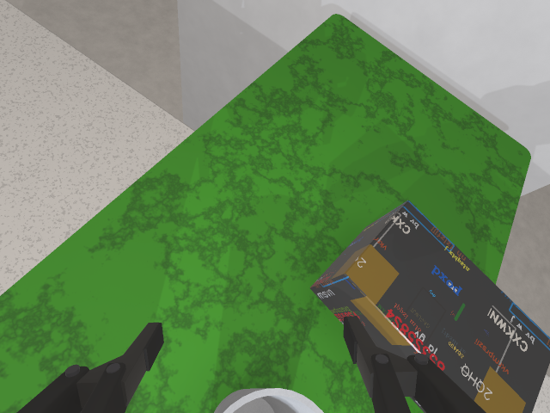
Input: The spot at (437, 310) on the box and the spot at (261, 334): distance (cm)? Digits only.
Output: 12.3
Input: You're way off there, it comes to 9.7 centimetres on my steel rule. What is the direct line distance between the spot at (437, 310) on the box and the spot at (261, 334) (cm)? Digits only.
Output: 9.7
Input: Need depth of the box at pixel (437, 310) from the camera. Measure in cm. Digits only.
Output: 15.4
